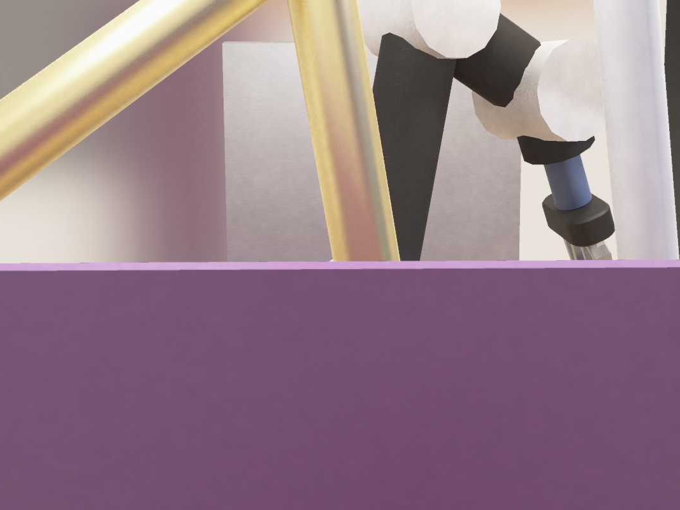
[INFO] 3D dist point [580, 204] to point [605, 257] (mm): 68
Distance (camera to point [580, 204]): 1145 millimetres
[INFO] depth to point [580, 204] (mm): 1145
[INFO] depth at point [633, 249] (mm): 911
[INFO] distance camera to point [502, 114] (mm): 1096
